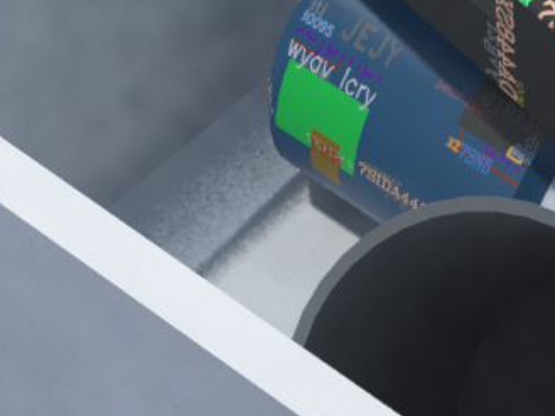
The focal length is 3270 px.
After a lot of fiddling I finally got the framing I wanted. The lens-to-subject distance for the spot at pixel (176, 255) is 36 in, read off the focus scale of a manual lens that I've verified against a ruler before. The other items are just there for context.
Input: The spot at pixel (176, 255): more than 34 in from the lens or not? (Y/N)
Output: Y.
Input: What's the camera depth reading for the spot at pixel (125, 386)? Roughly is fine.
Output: 27 in.
